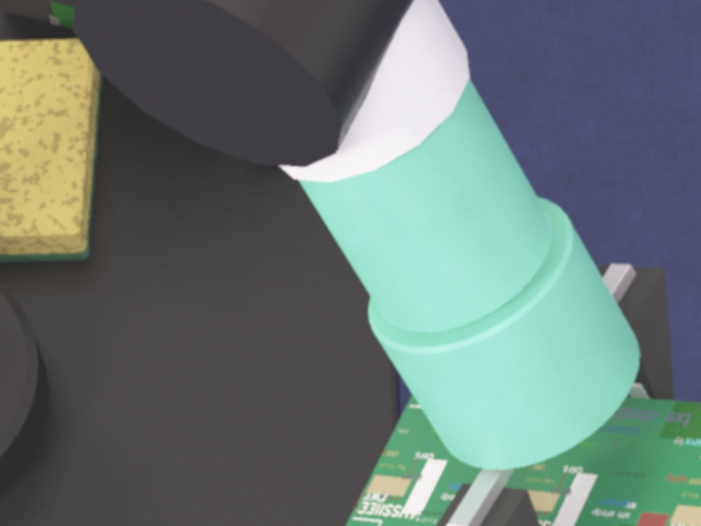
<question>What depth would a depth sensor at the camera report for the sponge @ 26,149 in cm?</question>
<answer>156.1 cm</answer>
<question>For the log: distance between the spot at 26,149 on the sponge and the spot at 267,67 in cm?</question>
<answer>50.1 cm</answer>
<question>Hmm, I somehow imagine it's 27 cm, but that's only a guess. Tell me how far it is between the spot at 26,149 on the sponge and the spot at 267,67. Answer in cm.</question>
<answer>50.1 cm</answer>
